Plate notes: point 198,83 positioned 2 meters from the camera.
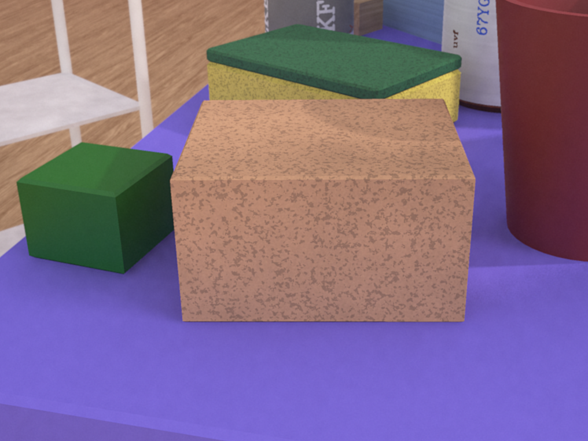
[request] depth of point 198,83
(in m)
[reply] 2 meters
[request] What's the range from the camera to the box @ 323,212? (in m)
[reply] 0.189 meters
